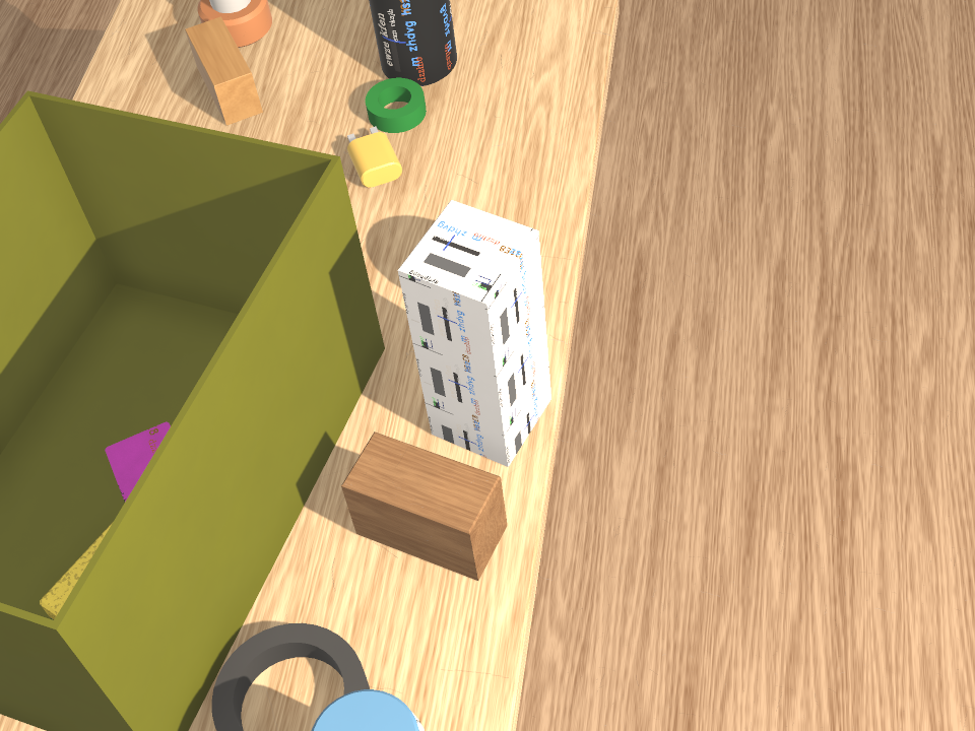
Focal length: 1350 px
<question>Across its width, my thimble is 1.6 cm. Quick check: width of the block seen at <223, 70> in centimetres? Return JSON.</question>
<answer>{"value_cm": 4.2}</answer>
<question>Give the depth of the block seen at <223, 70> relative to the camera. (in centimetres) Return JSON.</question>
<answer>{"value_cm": 127}</answer>
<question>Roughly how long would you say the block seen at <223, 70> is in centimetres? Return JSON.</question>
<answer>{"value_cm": 10.6}</answer>
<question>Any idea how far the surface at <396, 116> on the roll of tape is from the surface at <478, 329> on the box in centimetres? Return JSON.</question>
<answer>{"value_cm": 41.6}</answer>
